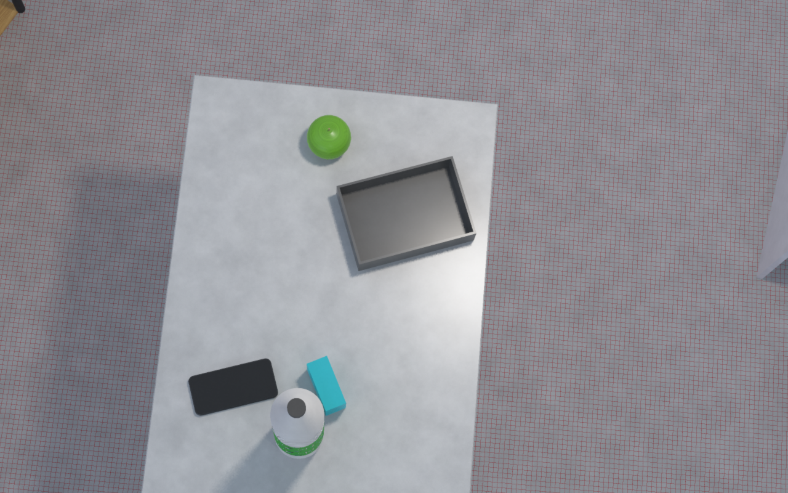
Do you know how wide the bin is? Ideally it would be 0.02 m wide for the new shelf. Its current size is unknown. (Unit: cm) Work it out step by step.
Depth ≈ 279.3 cm
Endpoints: (346, 229), (465, 197)
Size in pixels = √((465 − 346)² + (229 − 197)²) = 123 px
Focal length ≈ 1510 px
Real size = depth × size in pixels ÷ focal length = 279.3 × 123 ÷ 1510 = 22.8 cm
